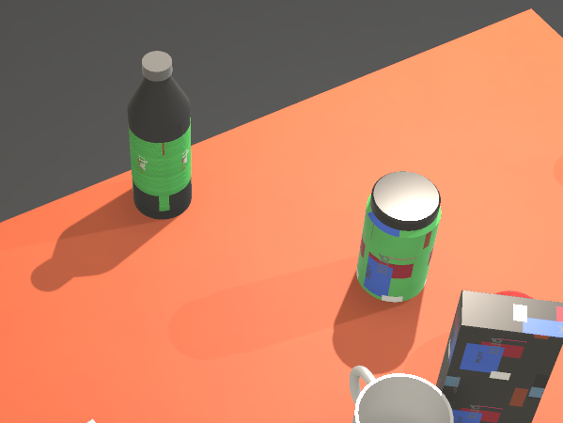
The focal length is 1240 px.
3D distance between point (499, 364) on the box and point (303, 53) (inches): 59
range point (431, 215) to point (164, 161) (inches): 11
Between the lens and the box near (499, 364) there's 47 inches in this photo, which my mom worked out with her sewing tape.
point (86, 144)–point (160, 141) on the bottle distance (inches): 47
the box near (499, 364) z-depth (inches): 47
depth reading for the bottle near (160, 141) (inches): 54
